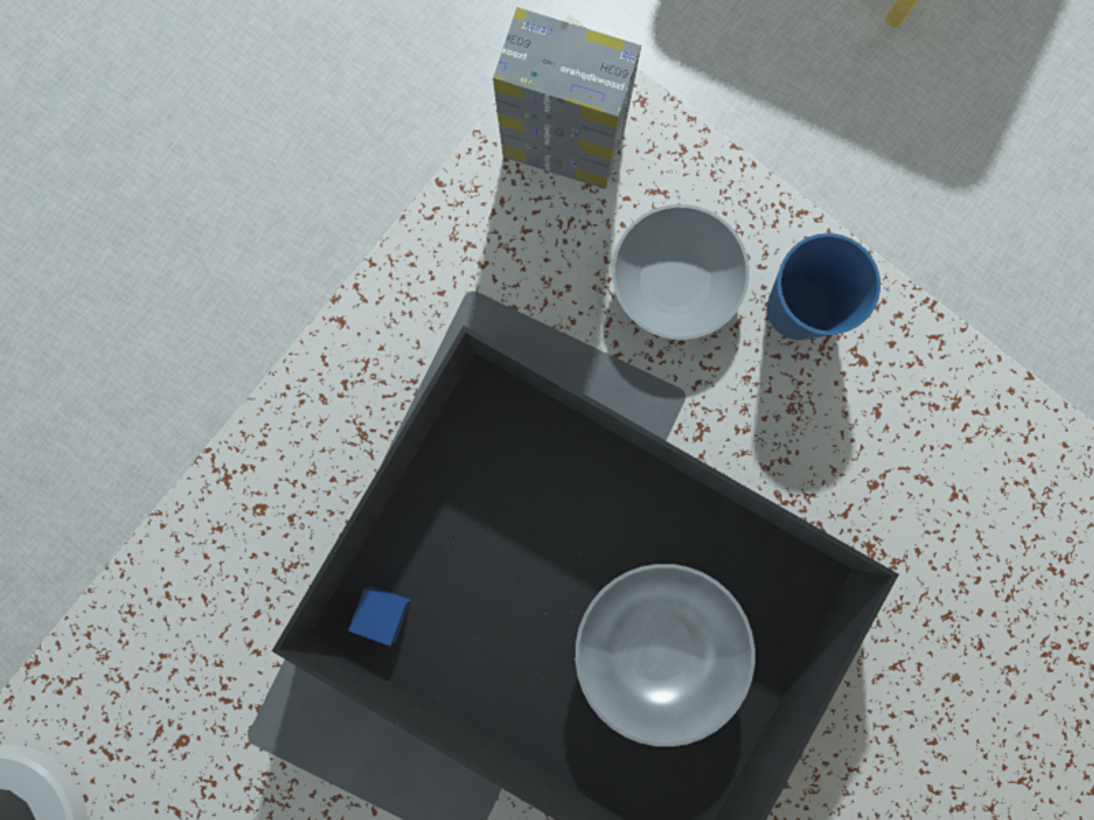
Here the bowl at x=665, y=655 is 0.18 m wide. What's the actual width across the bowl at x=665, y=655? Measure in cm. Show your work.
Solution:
Real span ≈ 18.0 cm (from the question)
There's nothing to calculate: the width is 18.0 cm.
